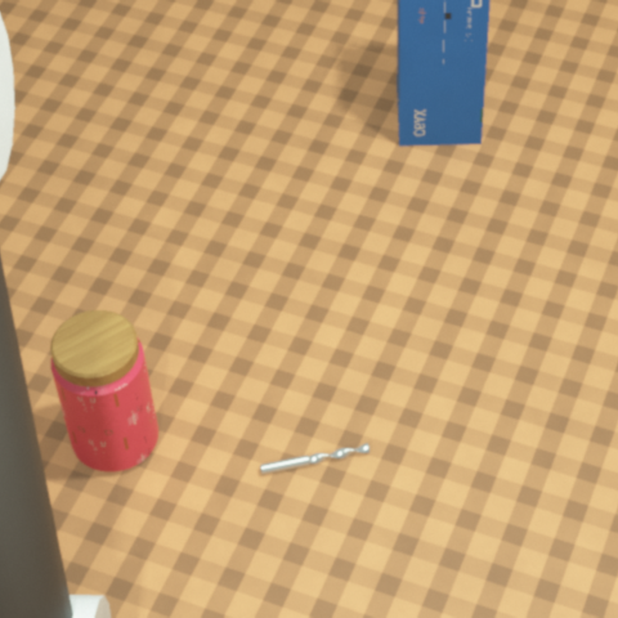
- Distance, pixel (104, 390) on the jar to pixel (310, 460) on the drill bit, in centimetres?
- Straight-line distance, pixel (104, 390) on the jar to pixel (310, 460) on the drill bit: 17.7 centimeters.
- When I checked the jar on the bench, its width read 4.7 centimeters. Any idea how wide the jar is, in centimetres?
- The span of the jar from edge to edge is 4.7 centimeters.
